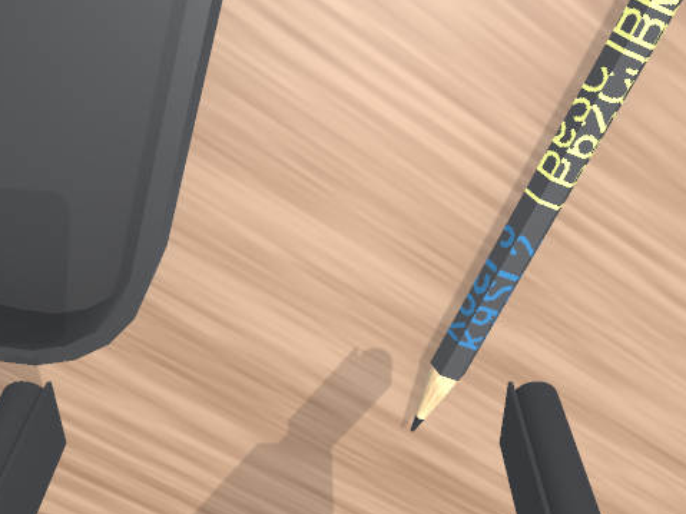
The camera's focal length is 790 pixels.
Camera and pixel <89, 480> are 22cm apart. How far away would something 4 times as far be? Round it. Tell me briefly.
That would be 88cm.

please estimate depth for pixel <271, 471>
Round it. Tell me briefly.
Pixel <271, 471> has a depth from the camera of 22cm.

